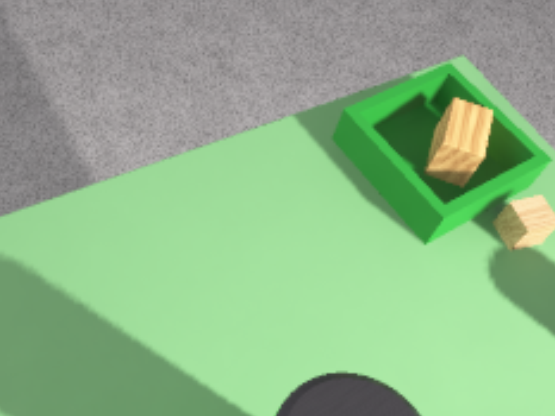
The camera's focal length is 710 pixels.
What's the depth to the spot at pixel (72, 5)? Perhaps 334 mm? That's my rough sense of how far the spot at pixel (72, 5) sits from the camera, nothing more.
Around 1543 mm.

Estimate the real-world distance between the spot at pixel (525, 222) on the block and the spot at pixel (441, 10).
It's about 1382 mm.

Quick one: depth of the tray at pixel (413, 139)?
Approximately 534 mm.

